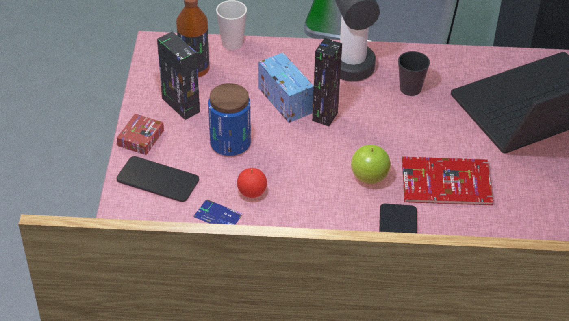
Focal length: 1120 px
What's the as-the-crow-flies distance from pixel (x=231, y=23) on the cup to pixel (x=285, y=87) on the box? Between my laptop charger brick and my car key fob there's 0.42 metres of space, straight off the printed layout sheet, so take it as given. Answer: Roughly 0.24 metres.
